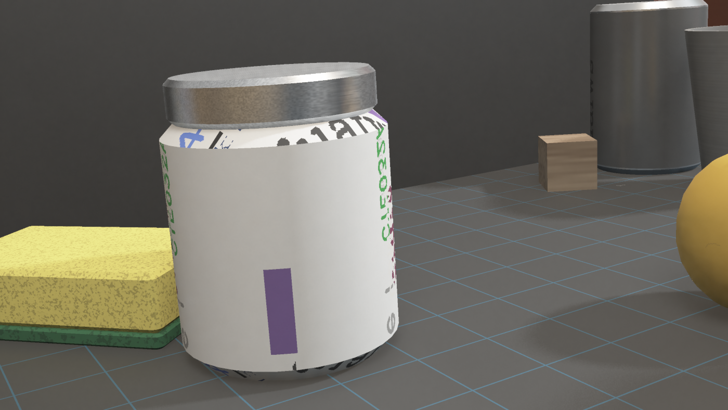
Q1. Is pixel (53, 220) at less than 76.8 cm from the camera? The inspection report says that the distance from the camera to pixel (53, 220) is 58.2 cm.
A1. yes

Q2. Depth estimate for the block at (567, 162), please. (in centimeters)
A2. 40.3 cm

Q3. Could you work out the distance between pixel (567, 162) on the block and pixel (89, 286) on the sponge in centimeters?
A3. 24.3 cm

